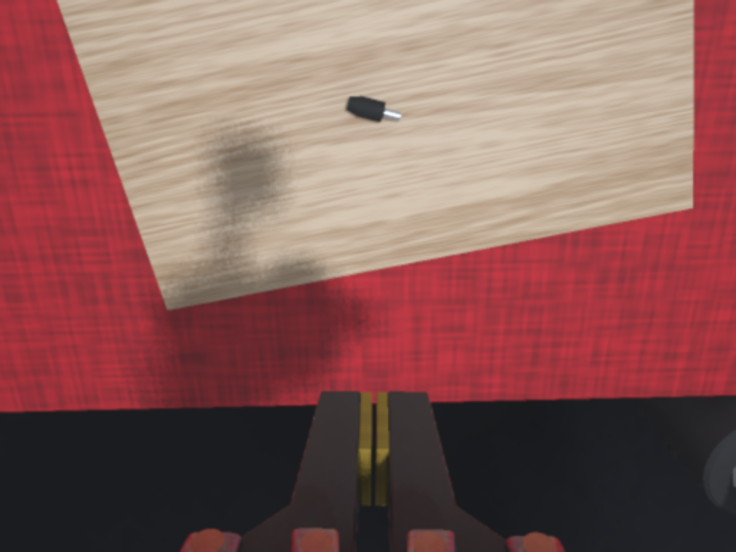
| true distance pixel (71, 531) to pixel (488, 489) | 528mm |
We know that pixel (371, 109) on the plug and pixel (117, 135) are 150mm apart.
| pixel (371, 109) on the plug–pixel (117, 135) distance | 150mm |
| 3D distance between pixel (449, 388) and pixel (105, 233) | 250mm |
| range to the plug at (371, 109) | 323mm |
